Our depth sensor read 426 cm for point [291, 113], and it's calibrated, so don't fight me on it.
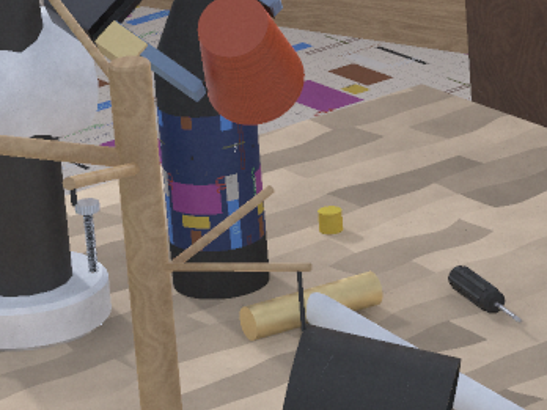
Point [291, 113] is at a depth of 426 cm.
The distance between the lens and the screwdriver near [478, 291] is 212 cm.
